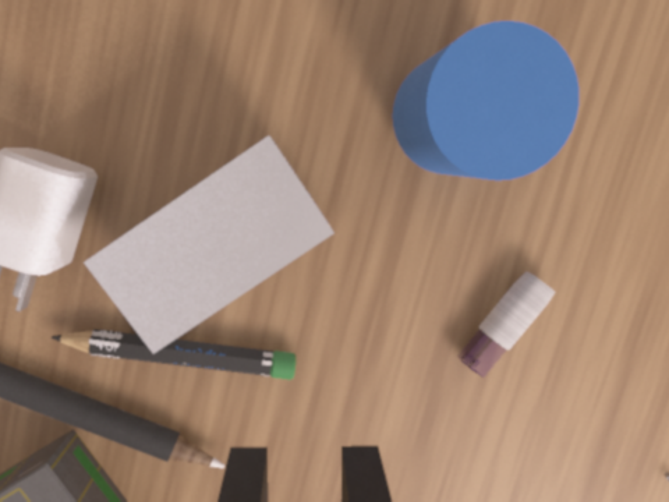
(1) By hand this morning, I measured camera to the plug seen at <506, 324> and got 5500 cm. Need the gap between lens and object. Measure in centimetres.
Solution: It looks closer to 22.6 cm, so I'd double-check that 5500 cm.
